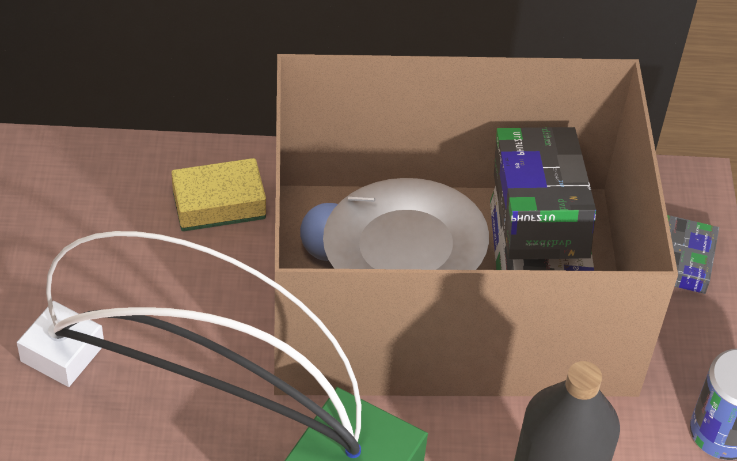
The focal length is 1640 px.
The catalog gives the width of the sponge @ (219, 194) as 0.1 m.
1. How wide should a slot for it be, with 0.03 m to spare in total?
0.13 m
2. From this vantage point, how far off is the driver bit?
1.8 m
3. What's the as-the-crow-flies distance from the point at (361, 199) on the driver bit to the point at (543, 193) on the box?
0.21 m
